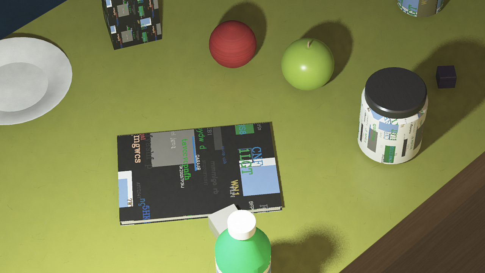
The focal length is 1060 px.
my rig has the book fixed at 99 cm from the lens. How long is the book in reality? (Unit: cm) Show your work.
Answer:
Depth = 99.0 cm, as given
Edges: (118, 181), (275, 166)
Apparent size = √((275 - 118)² + (181 - 166)²) = 158 px
Physical size = depth · apparent size / focal length = 99.0 · 158 / 1060 = 14.8 cm
